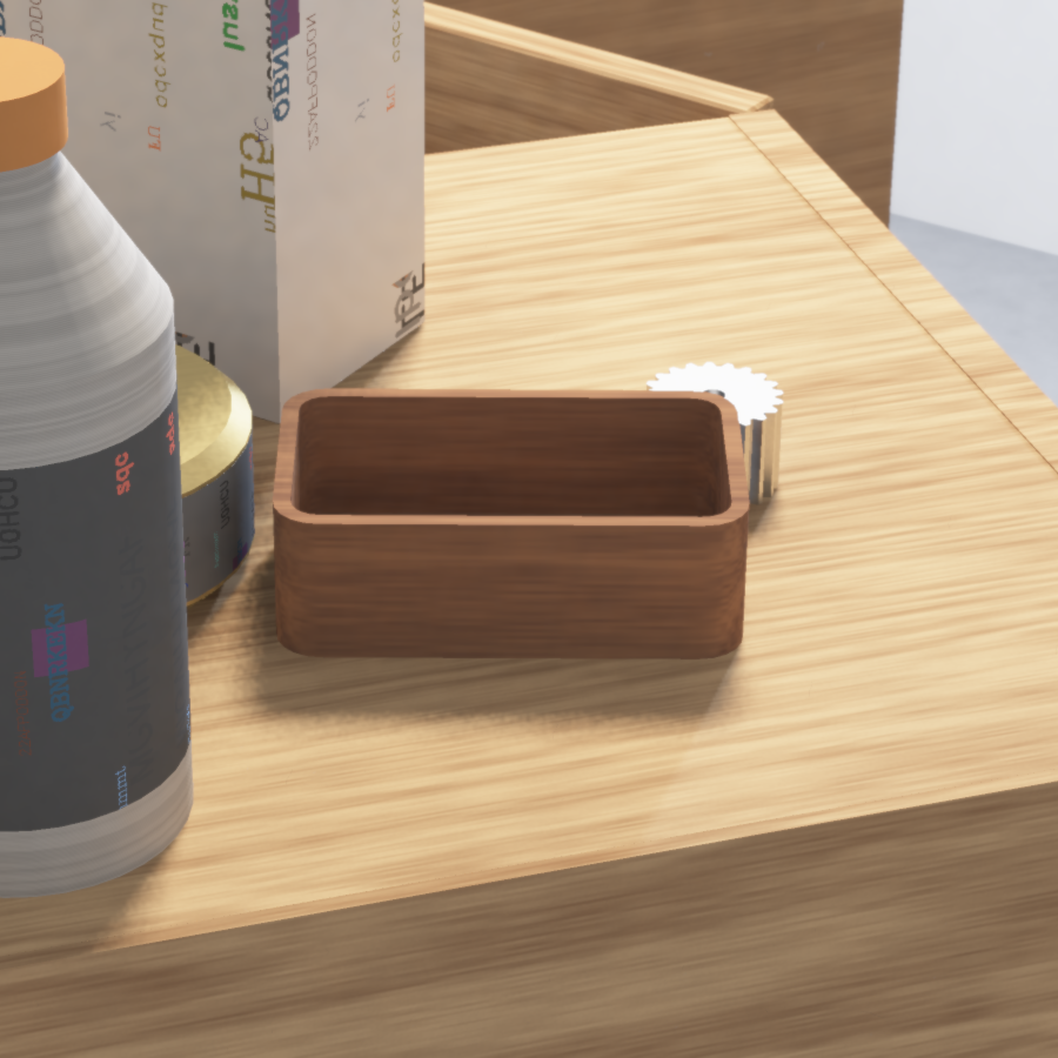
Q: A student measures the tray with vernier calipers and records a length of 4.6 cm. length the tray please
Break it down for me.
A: Physical span = 4.6 cm (given)
Answer: 4.6 cm
